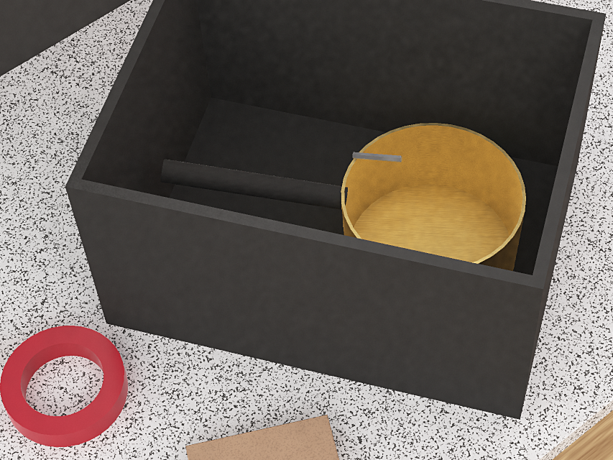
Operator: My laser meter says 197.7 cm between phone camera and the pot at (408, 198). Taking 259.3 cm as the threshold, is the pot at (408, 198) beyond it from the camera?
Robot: no
